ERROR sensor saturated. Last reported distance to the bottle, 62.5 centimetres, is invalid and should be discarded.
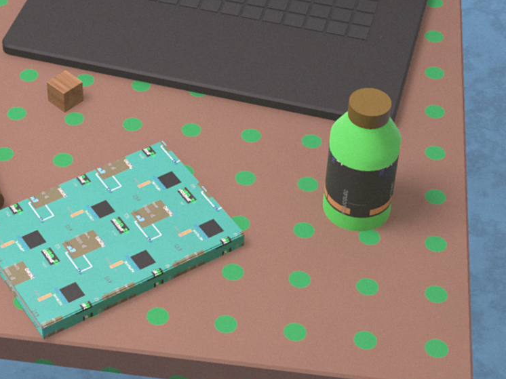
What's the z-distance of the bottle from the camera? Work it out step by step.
Actual span: about 5.0 cm
Endpoints: (328, 154), (397, 164)
Span in the image = sqrt((397 - 328)^2 + (164 - 154)^2) = 70 px
Focal length: about 1380 px
Distance = focal length * actual span / span in the image = 1380 * 5.0 / 70 = 98.6 cm
